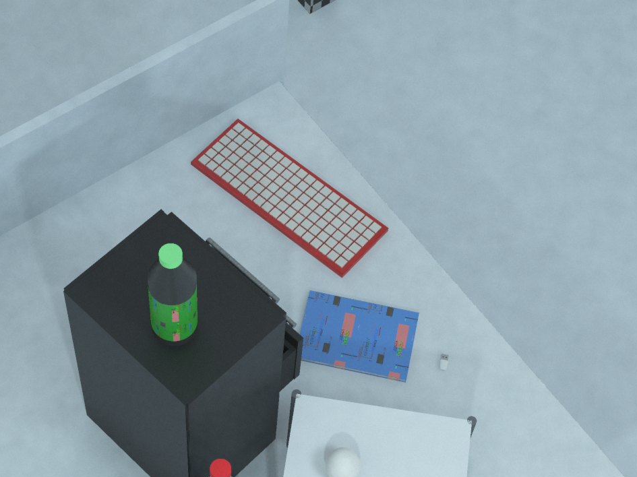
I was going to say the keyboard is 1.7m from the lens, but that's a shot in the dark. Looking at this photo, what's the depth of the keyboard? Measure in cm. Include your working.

True size ≈ 35.7 cm
Opposite edges: (214, 139), (365, 253)
Size in pixels = √((365 − 214)² + (253 − 139)²) = 189 px
Focal length ≈ 1470 px
Distance from the camera = focal length × true size / size in pixels = 1470 × 35.7 / 189 = 277.7 cm
